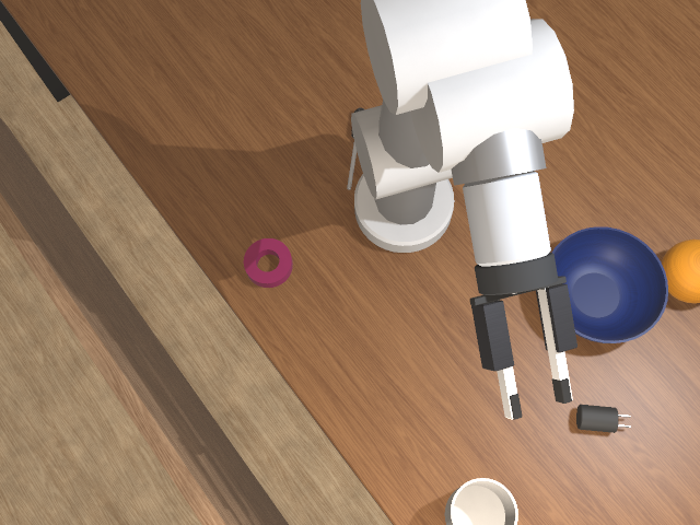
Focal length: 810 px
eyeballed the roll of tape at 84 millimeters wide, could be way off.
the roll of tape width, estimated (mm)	65
